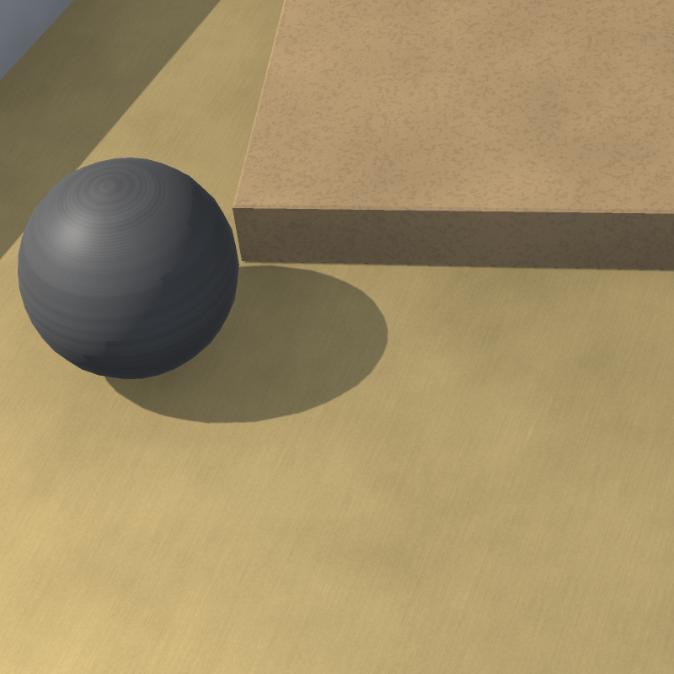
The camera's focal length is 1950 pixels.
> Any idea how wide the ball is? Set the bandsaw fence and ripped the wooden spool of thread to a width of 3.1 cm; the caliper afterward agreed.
6.5 cm.
